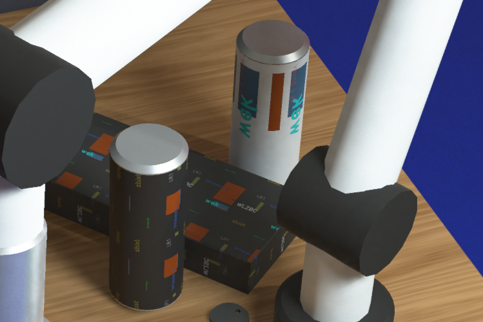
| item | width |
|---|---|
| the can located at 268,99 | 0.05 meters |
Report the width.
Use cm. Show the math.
Real size: about 5.0 cm (your figure)
Answer: 5.0 cm
